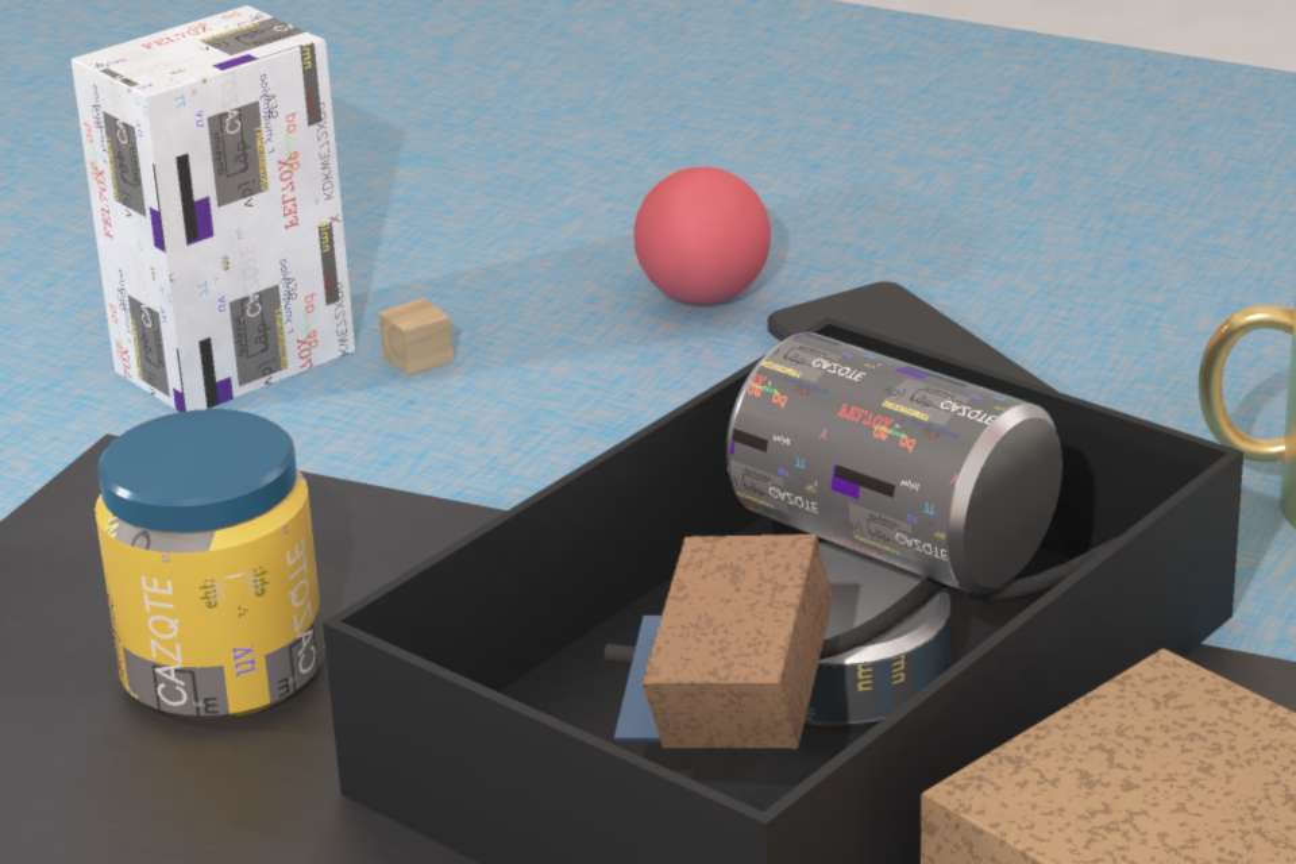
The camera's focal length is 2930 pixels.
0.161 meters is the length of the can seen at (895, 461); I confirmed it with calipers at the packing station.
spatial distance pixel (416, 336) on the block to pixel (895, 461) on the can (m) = 0.451
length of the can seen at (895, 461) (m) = 0.161
